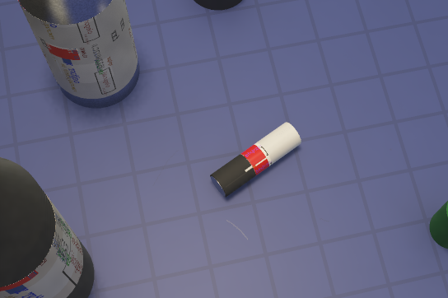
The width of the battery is 1.8 cm.
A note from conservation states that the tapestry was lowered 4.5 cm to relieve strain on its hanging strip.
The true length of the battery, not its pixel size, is 6.7 cm.
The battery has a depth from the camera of 48 cm.
